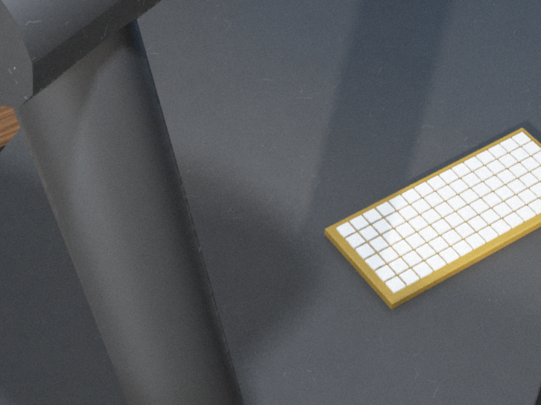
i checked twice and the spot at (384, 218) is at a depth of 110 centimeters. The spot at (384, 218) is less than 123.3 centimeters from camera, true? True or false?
True.
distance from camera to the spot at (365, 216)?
109.9 centimeters.
